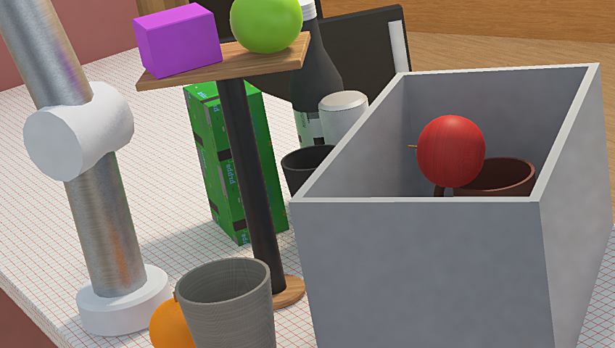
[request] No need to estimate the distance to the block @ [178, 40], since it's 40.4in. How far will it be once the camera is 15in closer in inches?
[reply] 25.4
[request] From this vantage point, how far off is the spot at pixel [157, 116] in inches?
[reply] 68.4
